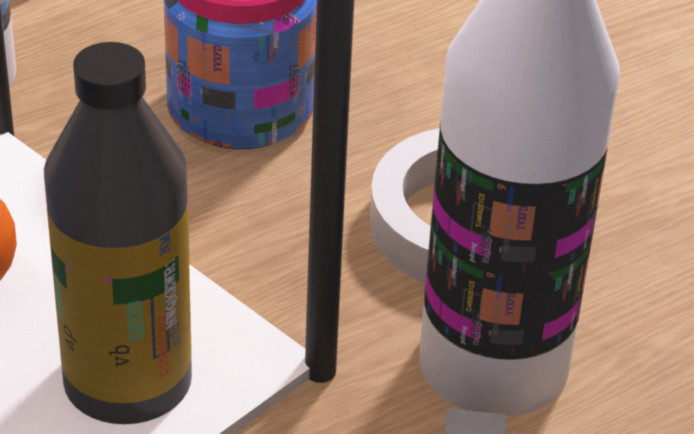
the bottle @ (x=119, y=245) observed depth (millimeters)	804
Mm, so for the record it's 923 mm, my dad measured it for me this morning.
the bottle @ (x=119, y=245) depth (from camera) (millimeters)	923
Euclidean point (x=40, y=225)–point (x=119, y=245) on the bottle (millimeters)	218
